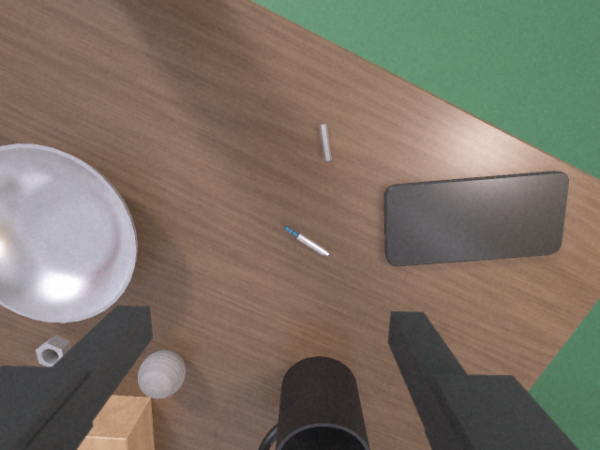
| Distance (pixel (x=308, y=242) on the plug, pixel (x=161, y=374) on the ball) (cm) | 17.8 |
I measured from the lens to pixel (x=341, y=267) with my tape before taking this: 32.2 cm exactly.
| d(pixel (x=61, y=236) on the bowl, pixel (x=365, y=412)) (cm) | 34.6 |
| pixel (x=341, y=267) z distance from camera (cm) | 32.2 |
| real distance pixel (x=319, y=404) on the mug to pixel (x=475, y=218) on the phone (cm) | 20.7 |
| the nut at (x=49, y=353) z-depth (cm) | 34.5 |
